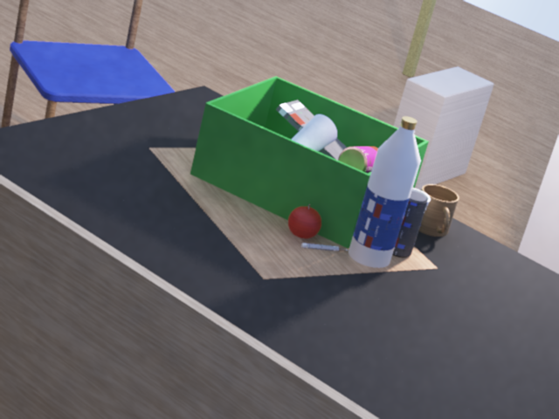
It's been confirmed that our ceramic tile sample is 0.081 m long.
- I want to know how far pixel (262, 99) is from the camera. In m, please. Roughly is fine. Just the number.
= 3.1
